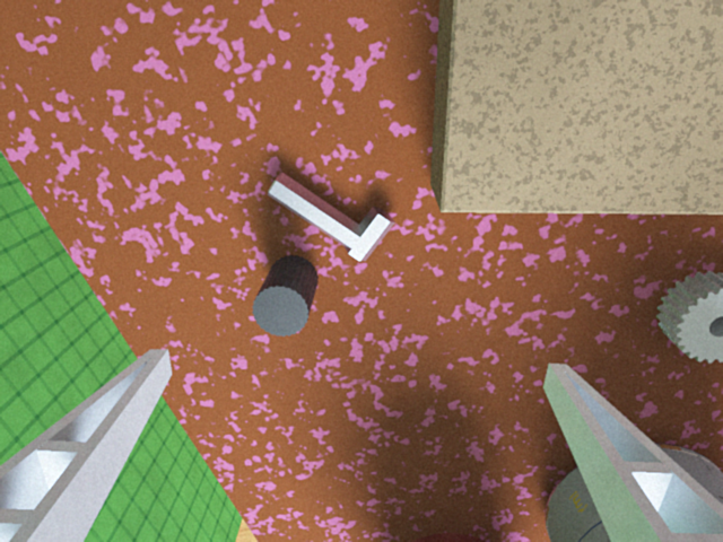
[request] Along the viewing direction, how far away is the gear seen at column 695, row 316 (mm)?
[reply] 163 mm
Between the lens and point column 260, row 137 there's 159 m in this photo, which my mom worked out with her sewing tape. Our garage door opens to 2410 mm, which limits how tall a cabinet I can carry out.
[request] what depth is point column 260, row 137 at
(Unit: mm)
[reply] That 159 m doesn't fit this picture. I'd estimate 159 mm.
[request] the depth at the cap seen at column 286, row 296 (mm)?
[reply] 152 mm
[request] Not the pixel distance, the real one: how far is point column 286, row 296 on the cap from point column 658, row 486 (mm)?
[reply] 105 mm
